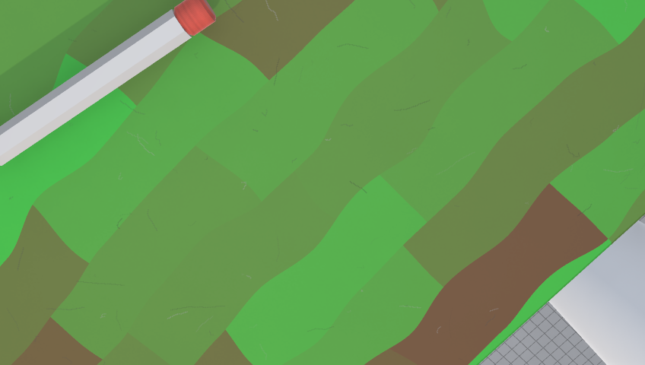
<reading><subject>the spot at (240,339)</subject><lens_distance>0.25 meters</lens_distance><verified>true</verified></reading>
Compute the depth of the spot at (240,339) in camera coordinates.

0.25 meters.

